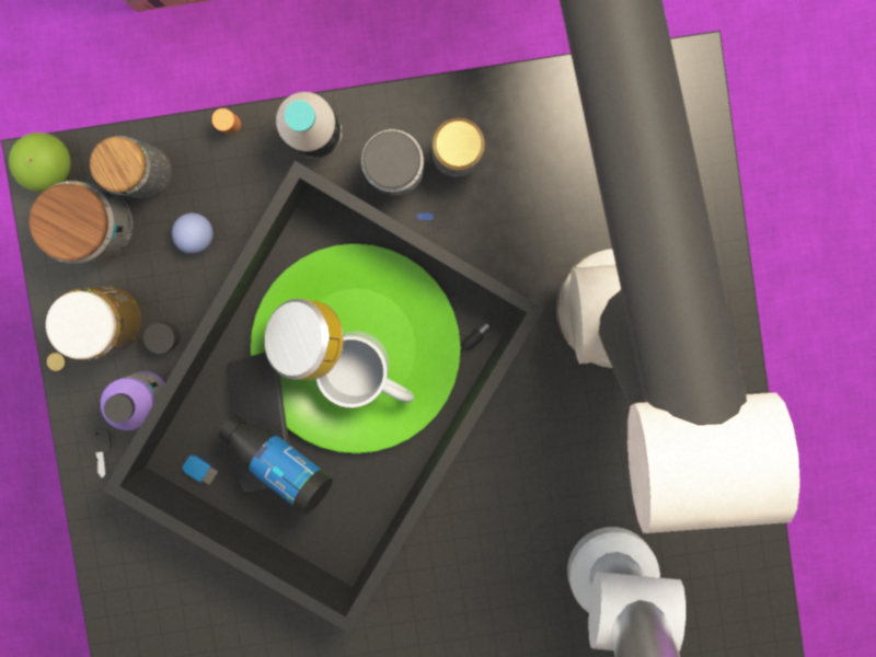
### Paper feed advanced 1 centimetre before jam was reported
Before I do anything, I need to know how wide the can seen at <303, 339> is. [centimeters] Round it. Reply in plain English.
Width-wise, the can seen at <303, 339> comes in at 9 centimetres.

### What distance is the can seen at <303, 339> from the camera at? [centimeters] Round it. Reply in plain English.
The distance from the camera to the can seen at <303, 339> is 128 centimetres.

